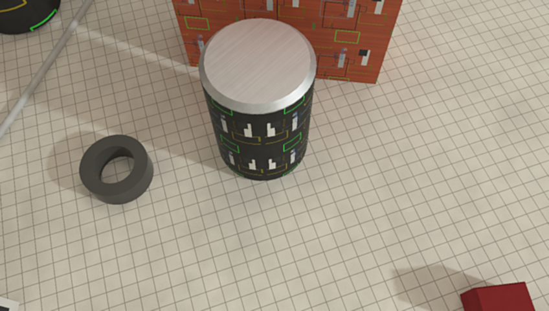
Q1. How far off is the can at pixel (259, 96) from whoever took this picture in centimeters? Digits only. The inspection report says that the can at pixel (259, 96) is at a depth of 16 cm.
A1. 16

